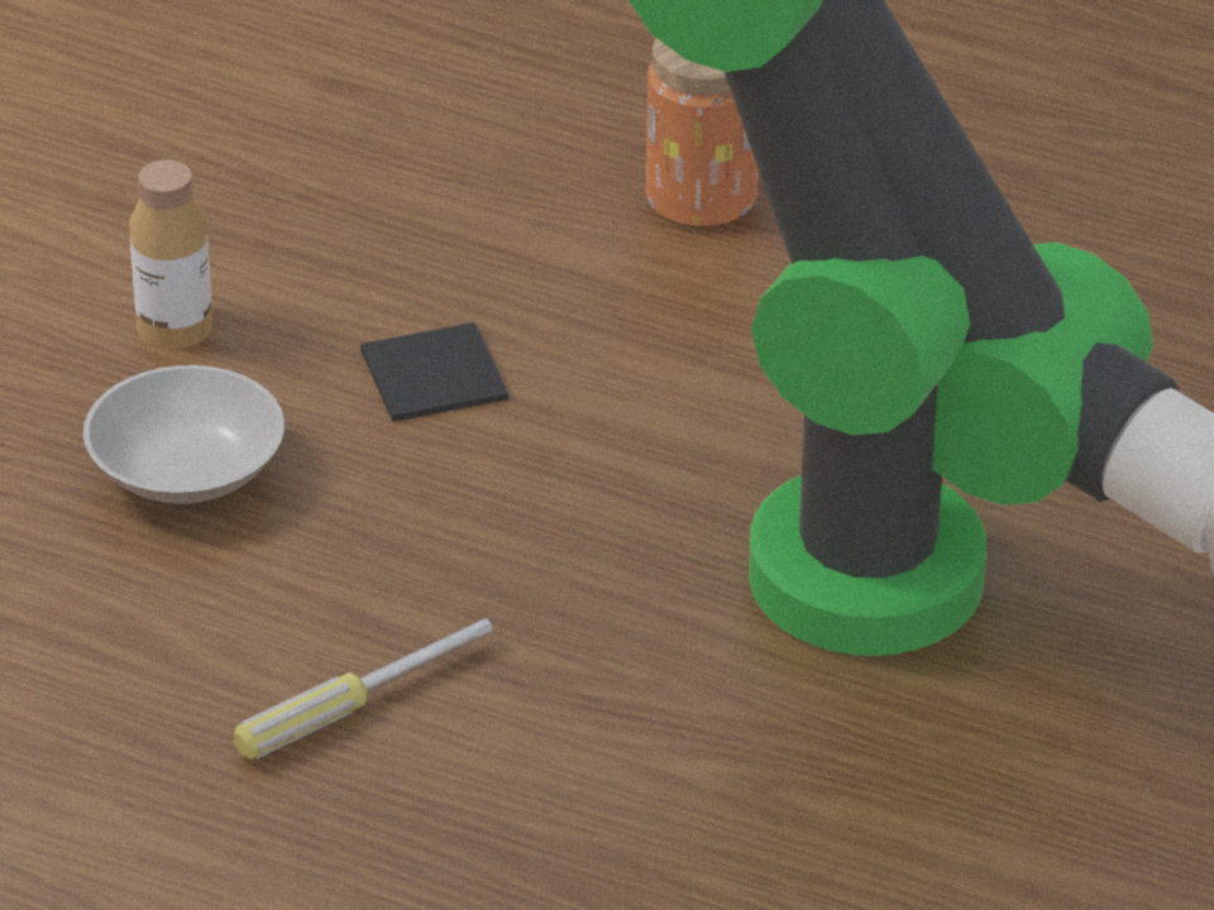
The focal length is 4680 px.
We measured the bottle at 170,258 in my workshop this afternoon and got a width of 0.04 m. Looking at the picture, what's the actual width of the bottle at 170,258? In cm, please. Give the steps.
Physical size ≈ 4.0 cm (your figure)
There's nothing to calculate: the width is 4.0 cm.
